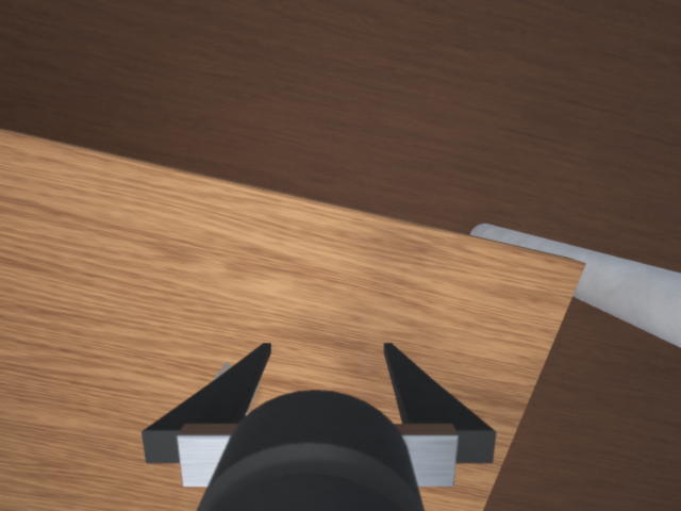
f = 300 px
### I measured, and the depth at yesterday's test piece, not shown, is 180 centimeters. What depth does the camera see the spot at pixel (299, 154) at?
Looks like 92 centimeters.

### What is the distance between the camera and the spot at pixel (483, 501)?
About 36 centimeters from the camera.

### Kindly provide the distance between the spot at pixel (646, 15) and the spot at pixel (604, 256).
About 83 centimeters.

